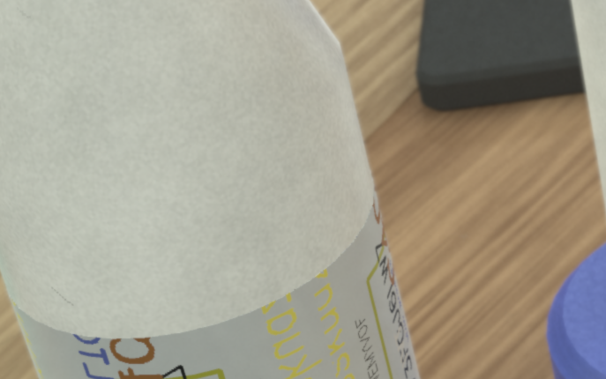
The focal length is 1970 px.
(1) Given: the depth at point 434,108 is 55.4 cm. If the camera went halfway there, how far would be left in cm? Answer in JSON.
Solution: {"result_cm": 27.7}
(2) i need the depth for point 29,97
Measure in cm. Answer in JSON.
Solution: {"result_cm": 27.4}
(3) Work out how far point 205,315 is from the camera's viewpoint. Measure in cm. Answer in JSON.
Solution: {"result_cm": 28.4}
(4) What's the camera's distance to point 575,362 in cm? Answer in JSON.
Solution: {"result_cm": 39.1}
